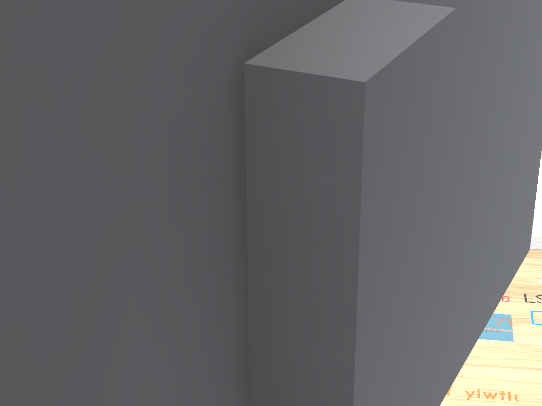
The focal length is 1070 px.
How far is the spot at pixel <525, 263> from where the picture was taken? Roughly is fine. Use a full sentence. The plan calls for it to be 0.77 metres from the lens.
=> The distance between the lens and the spot at pixel <525, 263> is 0.71 metres.
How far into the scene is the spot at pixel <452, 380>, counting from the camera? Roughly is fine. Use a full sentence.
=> The spot at pixel <452, 380> is at a depth of 0.44 metres.
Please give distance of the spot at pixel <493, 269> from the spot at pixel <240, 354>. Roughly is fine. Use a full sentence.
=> Measured in 3D, the distance from the spot at pixel <493, 269> to the spot at pixel <240, 354> is 0.26 metres.
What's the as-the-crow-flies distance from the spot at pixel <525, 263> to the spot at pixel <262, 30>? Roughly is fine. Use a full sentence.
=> The 3D distance between the spot at pixel <525, 263> and the spot at pixel <262, 30> comes to 0.53 metres.
